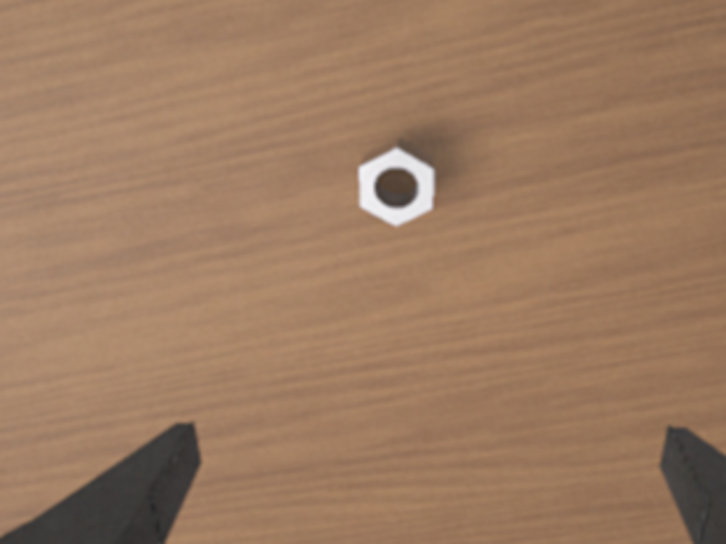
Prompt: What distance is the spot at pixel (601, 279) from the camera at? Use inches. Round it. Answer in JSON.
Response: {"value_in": 9}

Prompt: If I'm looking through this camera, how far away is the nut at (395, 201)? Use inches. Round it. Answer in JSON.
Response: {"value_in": 9}

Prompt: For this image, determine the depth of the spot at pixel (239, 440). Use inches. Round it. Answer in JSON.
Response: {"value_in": 12}

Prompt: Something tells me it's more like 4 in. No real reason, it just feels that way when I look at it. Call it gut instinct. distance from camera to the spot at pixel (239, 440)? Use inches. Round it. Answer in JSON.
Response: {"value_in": 12}

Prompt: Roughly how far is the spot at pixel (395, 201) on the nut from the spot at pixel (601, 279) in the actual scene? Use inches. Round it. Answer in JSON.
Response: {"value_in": 4}

